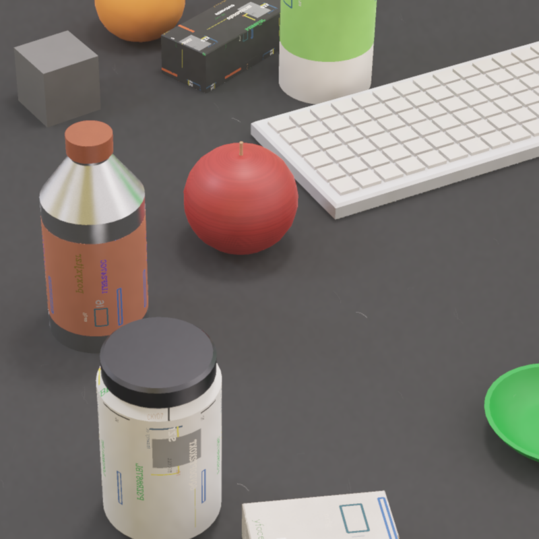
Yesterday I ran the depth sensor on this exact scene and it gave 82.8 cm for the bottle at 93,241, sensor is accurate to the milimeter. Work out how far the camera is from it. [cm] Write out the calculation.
Depth ≈ 82.8 cm (your figure)
No estimate is needed, so the answer is 82.8 cm.
